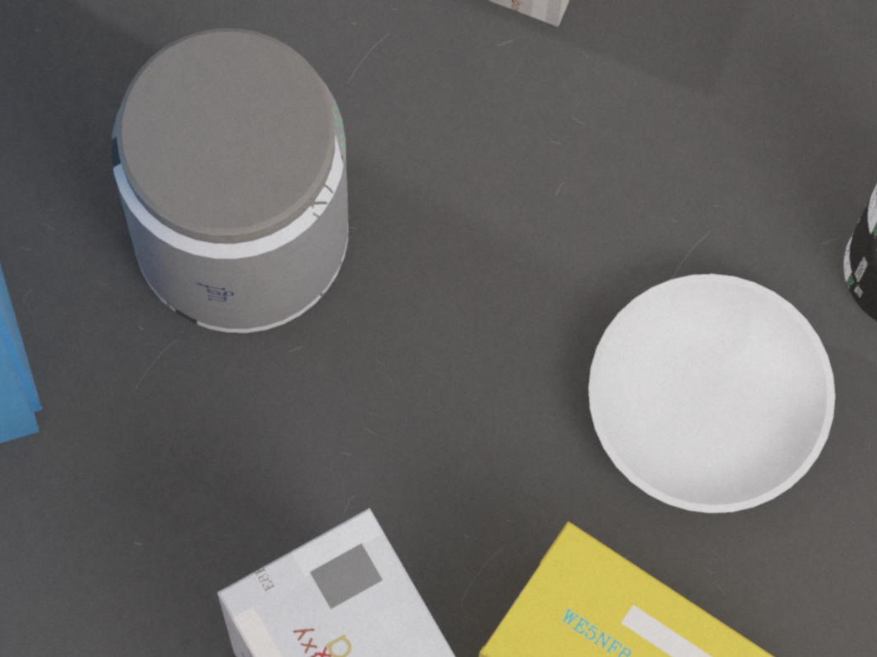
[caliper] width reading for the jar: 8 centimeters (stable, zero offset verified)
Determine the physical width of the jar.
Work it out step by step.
Physical size ~ 8.0 cm (from the question)
There's nothing to calculate: the width is 8.0 cm.
